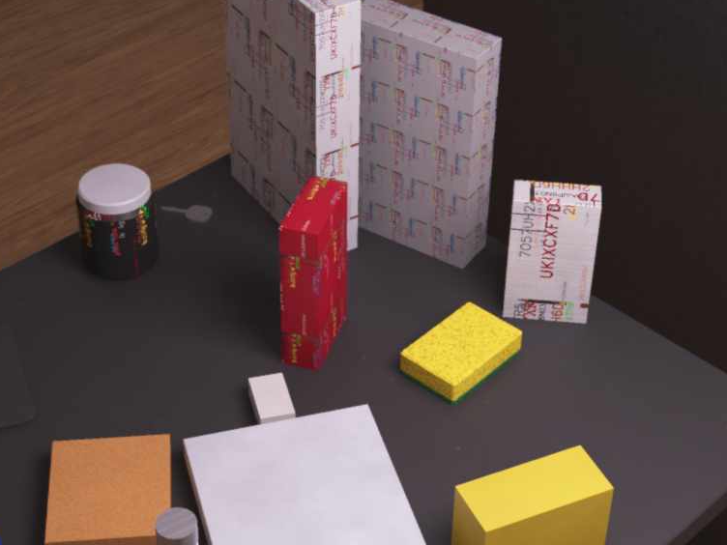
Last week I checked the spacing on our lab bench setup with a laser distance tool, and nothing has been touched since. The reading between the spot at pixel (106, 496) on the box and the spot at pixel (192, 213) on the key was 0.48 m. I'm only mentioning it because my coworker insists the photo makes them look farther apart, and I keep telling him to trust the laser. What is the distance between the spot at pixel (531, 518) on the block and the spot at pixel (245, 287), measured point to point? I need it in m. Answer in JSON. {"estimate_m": 0.51}
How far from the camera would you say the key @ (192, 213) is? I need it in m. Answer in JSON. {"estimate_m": 1.87}
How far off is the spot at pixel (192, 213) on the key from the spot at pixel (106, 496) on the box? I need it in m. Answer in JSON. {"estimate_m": 0.48}
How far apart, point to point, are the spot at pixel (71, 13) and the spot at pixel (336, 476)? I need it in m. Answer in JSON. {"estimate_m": 2.25}
